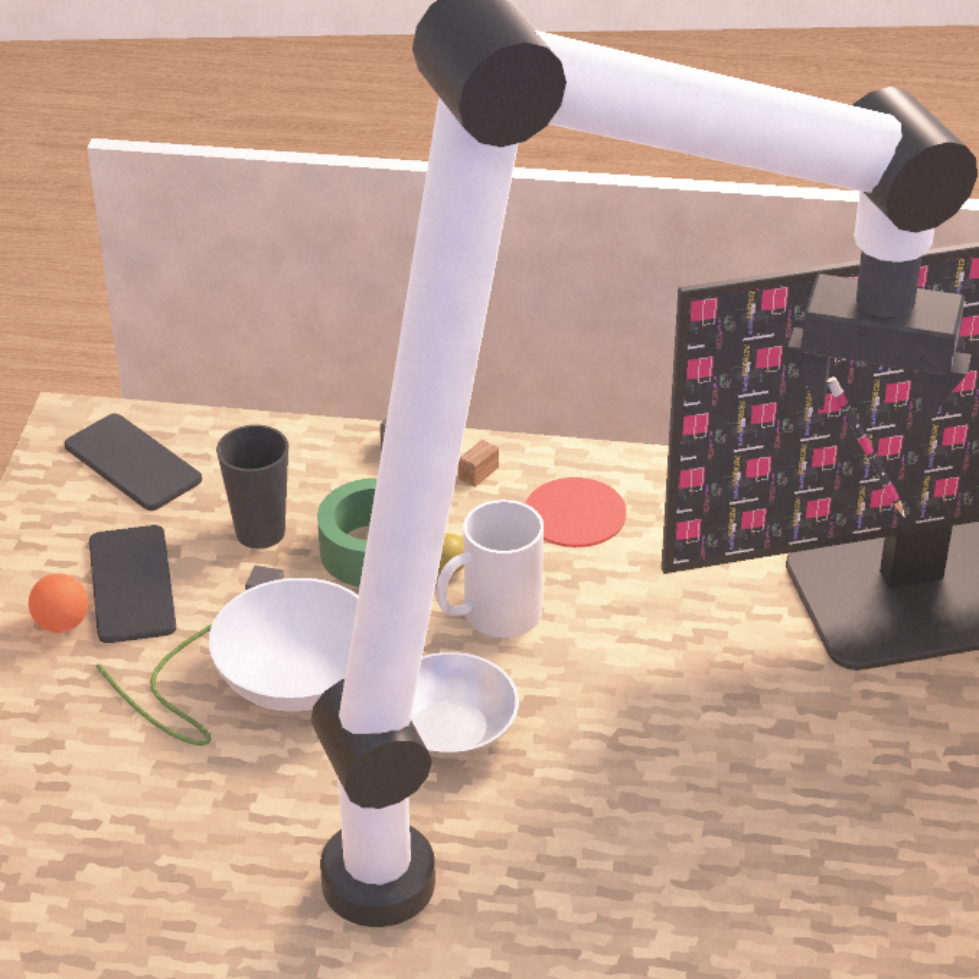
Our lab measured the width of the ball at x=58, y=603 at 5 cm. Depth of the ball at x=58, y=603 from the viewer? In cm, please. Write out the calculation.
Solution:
True size = 5.0 cm (as stated)
Edges: (29, 602), (87, 602)
Size in the image = 87 - 29 = 58 px
Focal length ≈ 2350 px
Depth = focal length × true size / size in the image = 2350 × 5.0 / 58 = 202.6 cm
